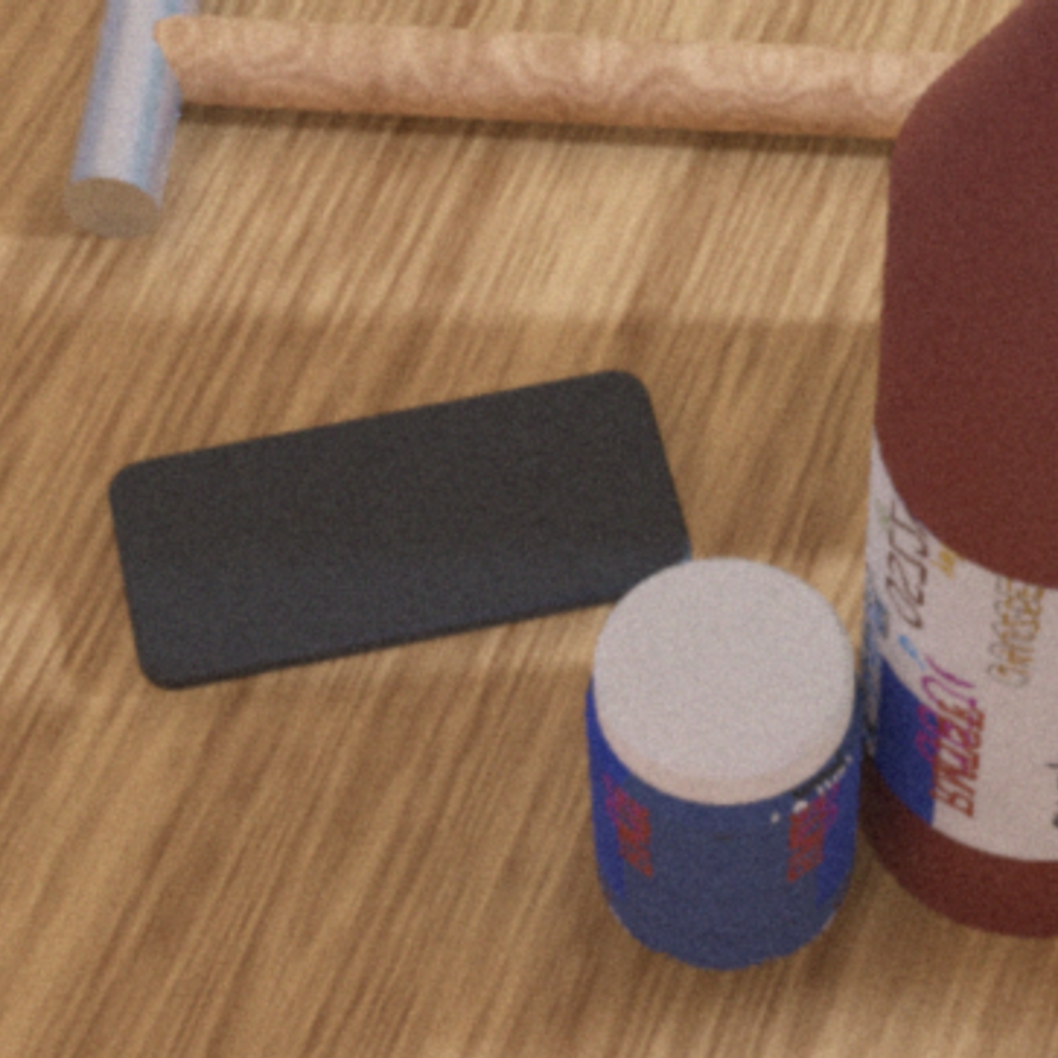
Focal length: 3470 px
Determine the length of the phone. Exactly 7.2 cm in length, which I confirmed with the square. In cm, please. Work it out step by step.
Physical size ~ 7.2 cm (as stated)
No estimate is needed, so the answer is 7.2 cm.
